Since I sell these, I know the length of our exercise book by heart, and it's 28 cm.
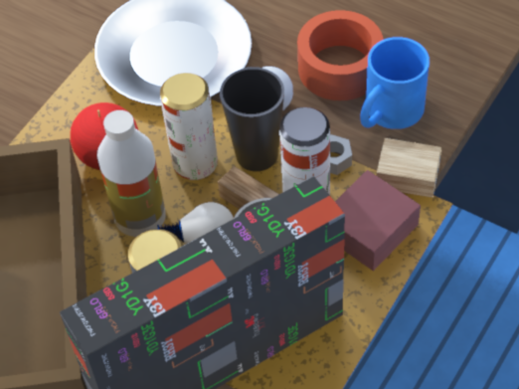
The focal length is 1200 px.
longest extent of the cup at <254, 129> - 12 cm.
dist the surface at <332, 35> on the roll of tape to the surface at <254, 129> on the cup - 23 cm.
